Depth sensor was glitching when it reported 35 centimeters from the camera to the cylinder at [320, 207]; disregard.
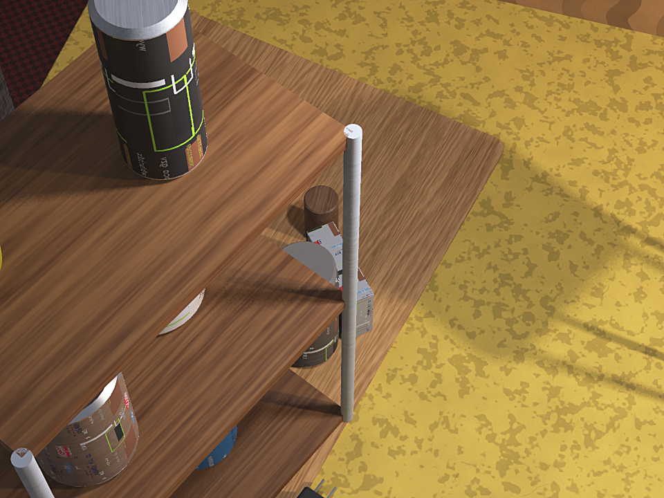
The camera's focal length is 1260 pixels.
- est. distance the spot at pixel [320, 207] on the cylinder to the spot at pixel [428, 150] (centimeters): 16.7
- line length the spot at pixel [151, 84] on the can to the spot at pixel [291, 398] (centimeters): 51.1
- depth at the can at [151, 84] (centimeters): 68.9
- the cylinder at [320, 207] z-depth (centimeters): 119.9
